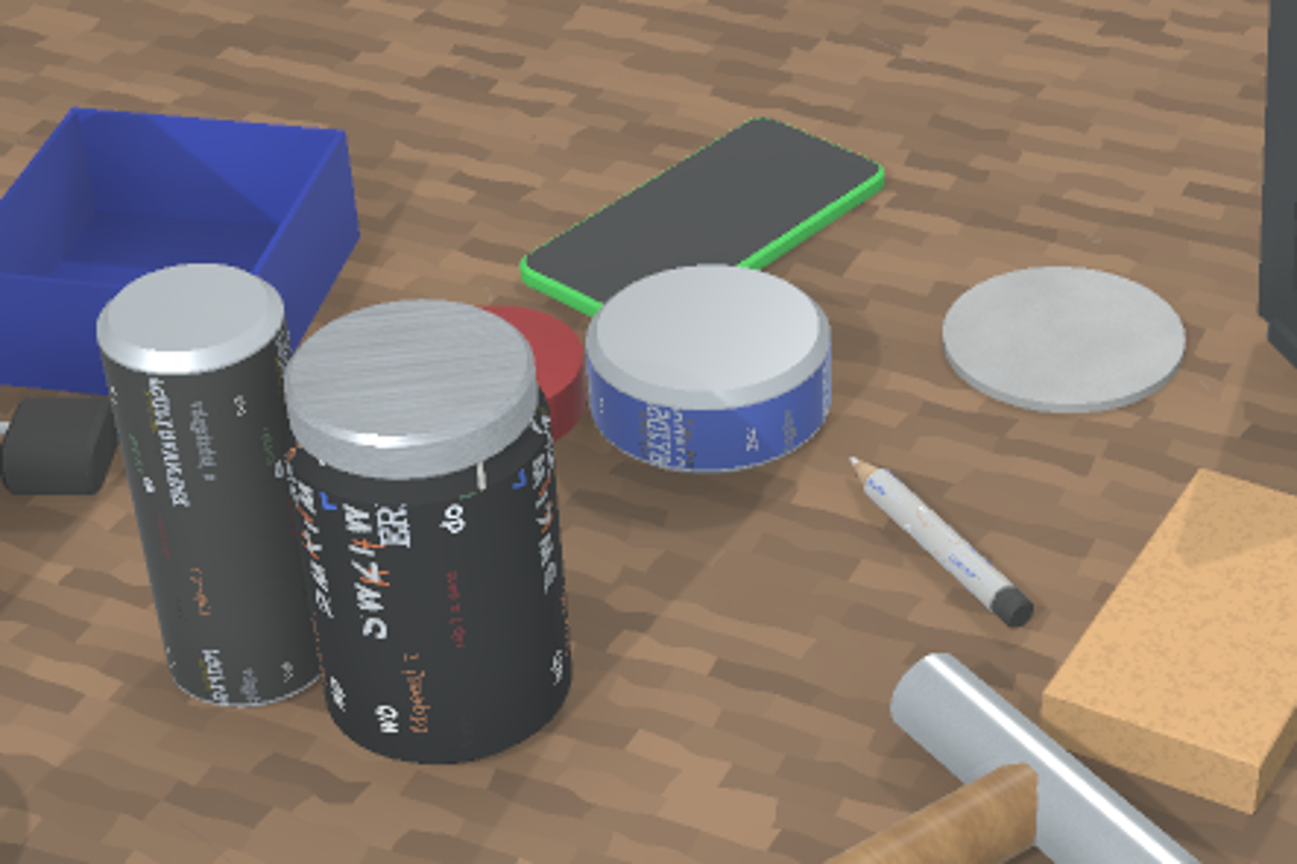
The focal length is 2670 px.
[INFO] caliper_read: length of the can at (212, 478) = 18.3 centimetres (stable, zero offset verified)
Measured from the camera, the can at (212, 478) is 101.4 centimetres away.
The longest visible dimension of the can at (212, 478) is 18.3 centimetres.
